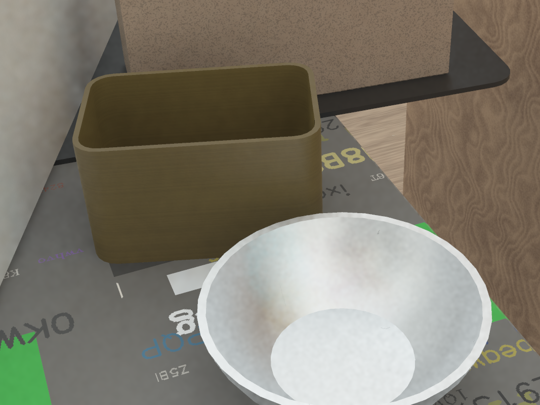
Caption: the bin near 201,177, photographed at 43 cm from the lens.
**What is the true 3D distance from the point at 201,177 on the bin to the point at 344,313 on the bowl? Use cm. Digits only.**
9.1

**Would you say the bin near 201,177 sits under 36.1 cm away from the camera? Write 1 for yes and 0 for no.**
0

